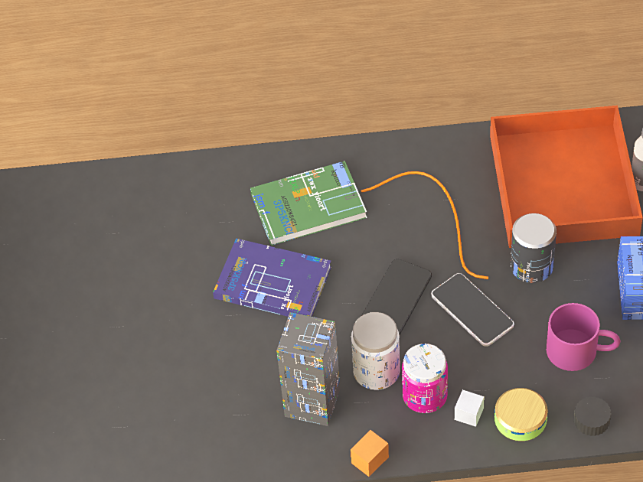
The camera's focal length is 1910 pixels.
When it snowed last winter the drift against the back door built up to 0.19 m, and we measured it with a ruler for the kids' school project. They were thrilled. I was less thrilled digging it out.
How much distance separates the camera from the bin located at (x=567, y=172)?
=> Roughly 3.42 m
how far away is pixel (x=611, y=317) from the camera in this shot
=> Roughly 3.23 m
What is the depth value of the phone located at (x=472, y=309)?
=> Roughly 3.25 m
